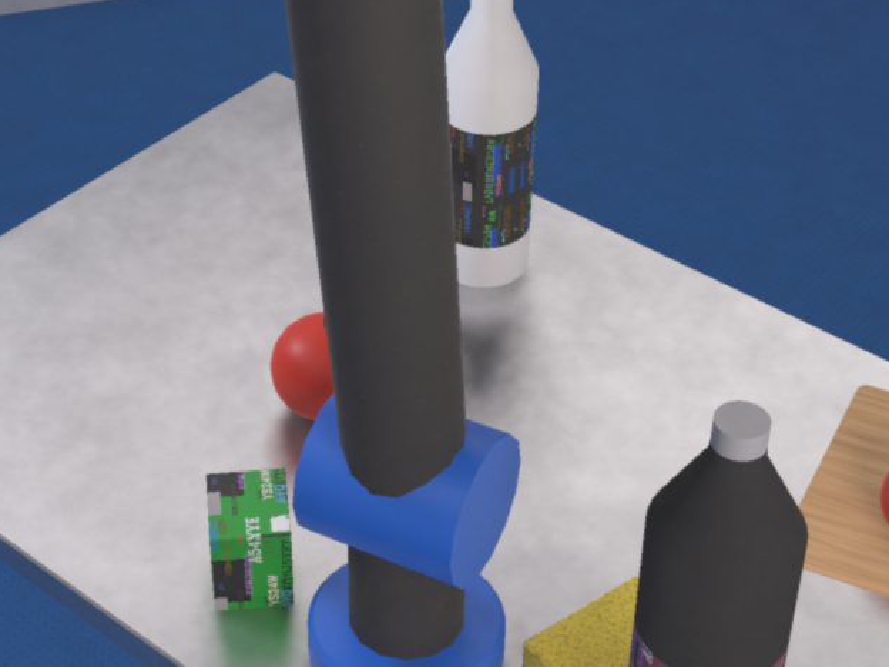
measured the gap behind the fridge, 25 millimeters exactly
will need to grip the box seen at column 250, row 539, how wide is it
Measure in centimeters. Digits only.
5.5
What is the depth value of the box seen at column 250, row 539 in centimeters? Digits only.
134.5
